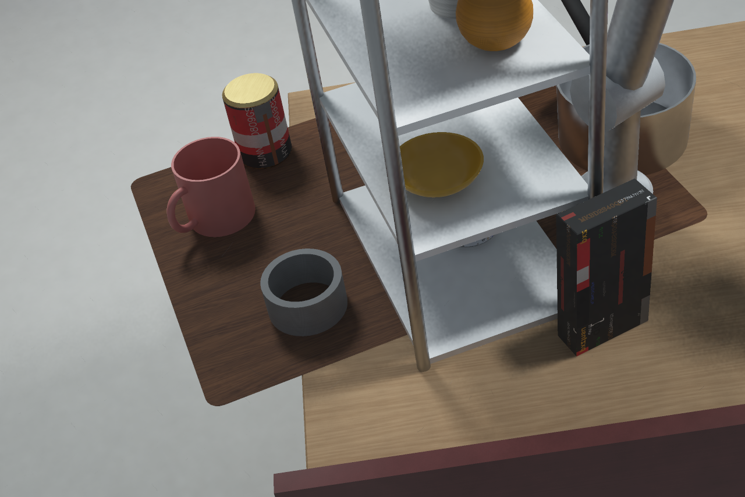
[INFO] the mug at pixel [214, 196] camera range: 51.9 inches.
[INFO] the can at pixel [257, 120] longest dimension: 5 inches.
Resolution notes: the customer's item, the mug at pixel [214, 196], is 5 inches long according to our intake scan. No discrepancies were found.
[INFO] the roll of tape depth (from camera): 50.3 inches.
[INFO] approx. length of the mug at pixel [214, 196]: 5 inches.
